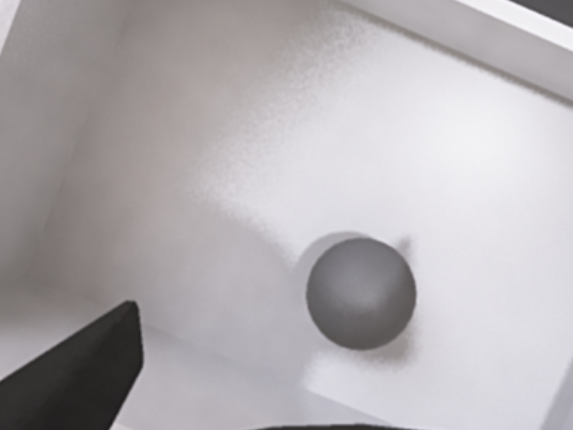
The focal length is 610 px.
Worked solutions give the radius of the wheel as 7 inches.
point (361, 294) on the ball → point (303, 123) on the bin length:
3 inches.
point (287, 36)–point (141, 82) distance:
2 inches.
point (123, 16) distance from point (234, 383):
6 inches.
